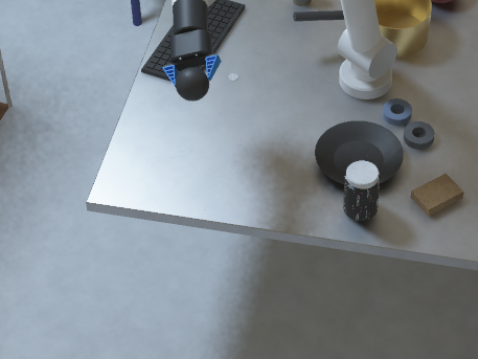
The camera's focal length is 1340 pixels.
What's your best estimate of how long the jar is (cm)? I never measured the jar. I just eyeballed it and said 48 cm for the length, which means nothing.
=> about 13 cm
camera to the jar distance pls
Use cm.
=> about 277 cm
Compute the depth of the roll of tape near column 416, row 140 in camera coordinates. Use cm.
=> about 299 cm
